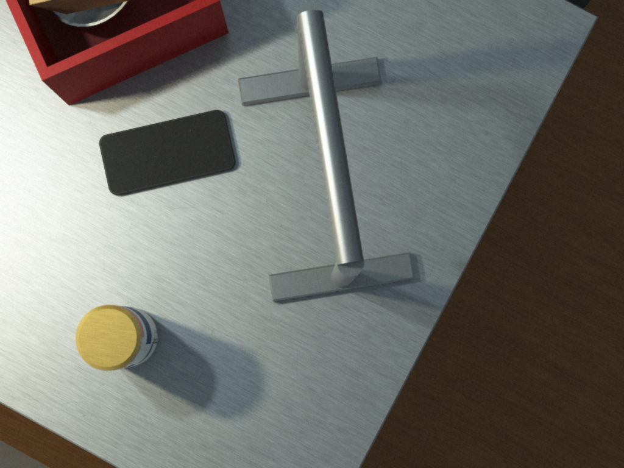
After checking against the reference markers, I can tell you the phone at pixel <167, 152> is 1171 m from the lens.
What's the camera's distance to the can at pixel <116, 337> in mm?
about 1039 millimeters
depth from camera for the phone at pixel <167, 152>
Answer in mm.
I think there's been a mix-up: it looks like 1171 millimeters, not 1171 m.
